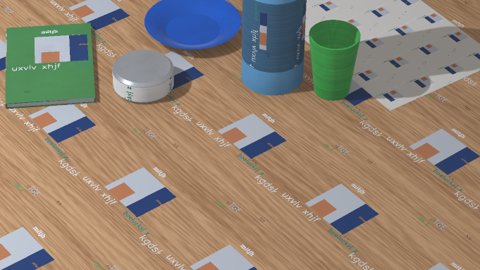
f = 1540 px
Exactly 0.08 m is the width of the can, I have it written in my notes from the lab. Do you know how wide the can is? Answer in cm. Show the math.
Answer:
True span ≈ 8.0 cm (your figure)
So the width is 8.0 cm.
